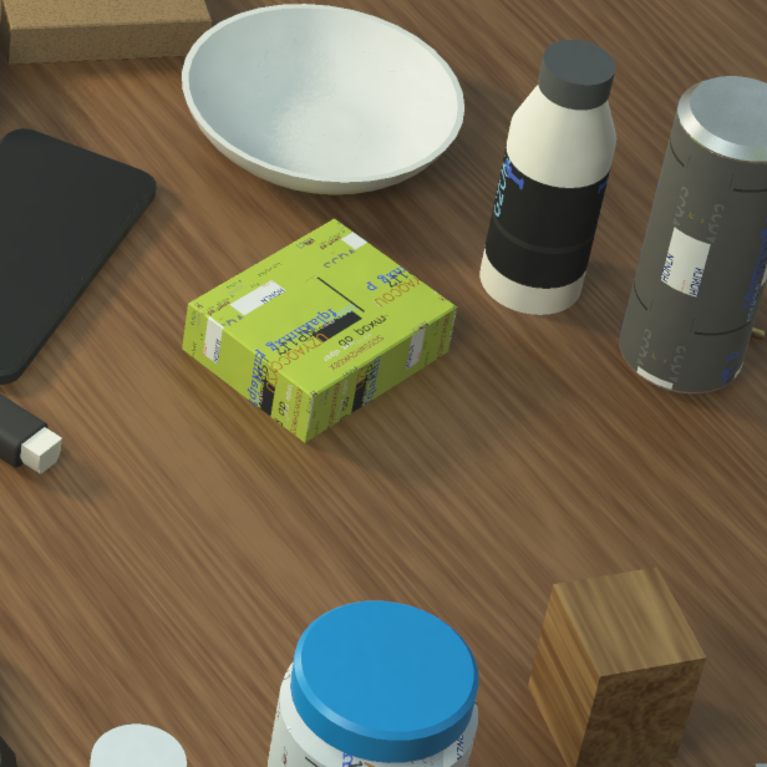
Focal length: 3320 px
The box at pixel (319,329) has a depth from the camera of 135 cm.
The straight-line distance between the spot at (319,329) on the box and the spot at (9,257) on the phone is 14 cm.
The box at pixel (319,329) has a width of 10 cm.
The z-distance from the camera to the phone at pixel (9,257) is 152 cm.
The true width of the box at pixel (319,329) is 10 cm.
